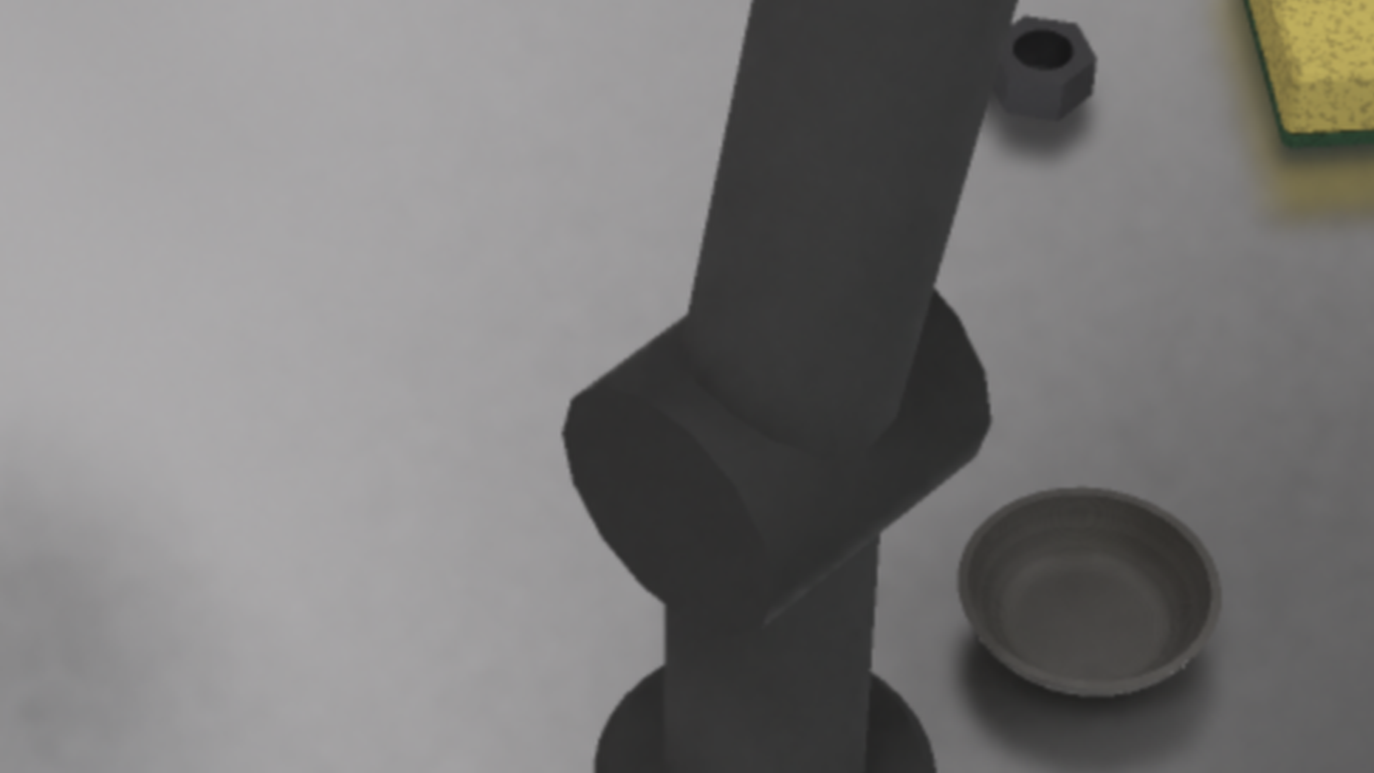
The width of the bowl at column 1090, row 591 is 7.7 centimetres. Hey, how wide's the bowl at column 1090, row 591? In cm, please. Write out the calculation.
Real span: about 7.7 cm (as stated)
No estimate is needed, so the answer is 7.7 cm.
